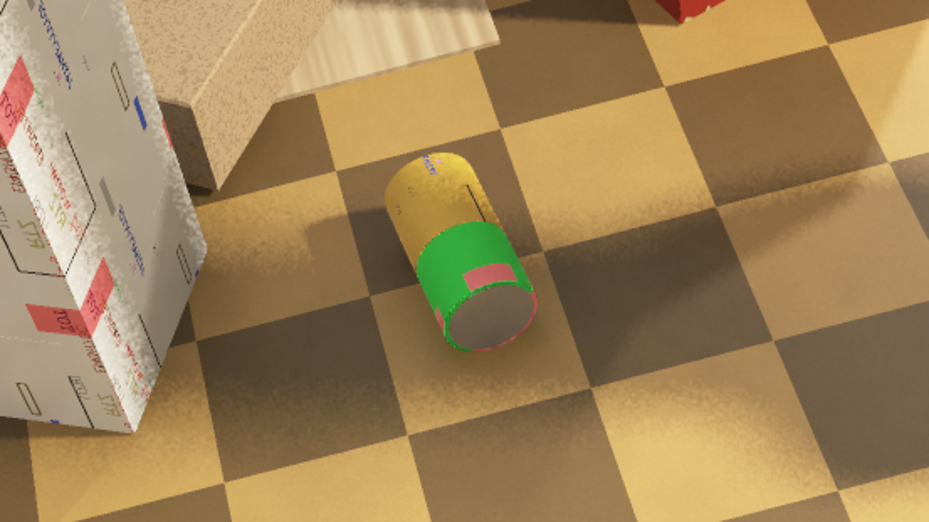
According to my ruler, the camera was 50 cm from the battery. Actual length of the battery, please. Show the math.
Distance ≈ 50.0 cm, as given
Opposite edges: (413, 162), (504, 343)
Span in the image = sqrt((504 - 413)^2 + (343 - 162)^2) = 203 px
Focal length ≈ 1870 px
True span = distance * span in the image / focal length = 50.0 * 203 / 1870 = 5.4 cm
